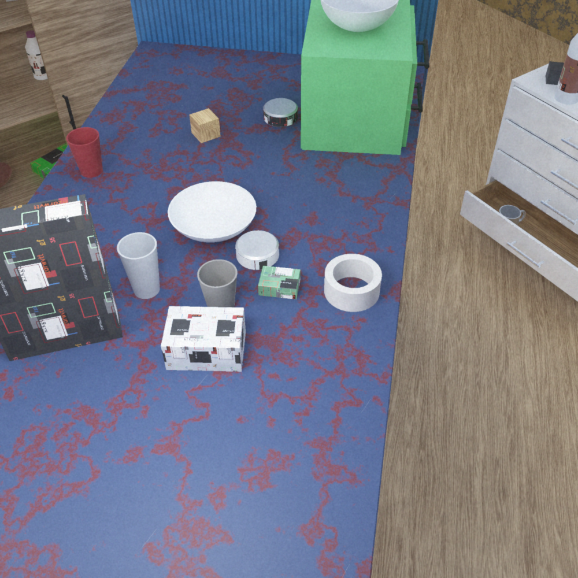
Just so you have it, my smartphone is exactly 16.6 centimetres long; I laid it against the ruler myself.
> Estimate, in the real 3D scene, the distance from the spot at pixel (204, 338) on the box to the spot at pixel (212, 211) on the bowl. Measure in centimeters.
I'd say 40.6 centimetres.
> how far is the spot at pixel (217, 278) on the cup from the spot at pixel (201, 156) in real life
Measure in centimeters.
Straight line: 45.3 centimetres.
